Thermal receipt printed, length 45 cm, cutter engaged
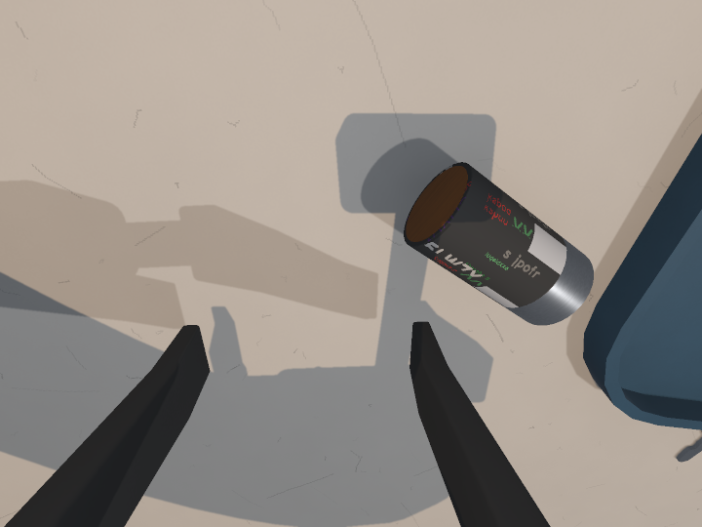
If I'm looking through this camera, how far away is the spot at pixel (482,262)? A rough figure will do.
13 cm.
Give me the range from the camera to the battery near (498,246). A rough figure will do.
12 cm.
